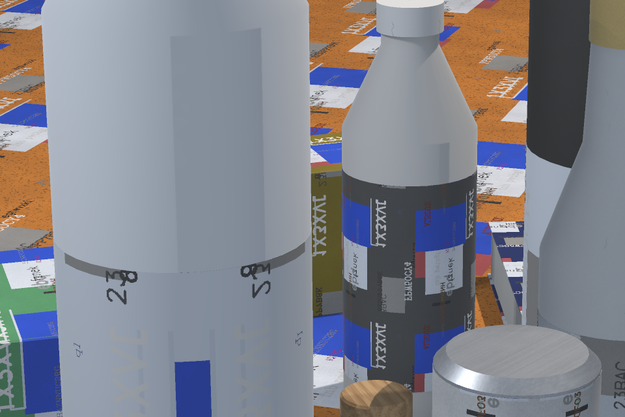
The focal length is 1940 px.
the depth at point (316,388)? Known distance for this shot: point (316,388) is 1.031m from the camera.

1.031m

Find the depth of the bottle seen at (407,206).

About 0.952m

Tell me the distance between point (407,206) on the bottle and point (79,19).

About 0.308m

